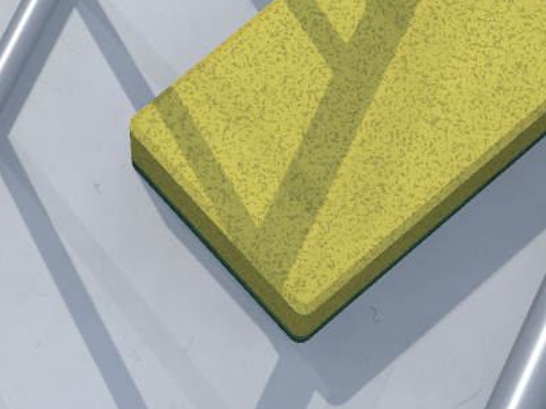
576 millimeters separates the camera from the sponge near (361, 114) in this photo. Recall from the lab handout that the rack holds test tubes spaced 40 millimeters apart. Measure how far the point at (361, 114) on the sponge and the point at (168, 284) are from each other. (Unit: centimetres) about 5.7 cm
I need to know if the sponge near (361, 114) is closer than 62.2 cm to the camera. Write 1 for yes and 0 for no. 1
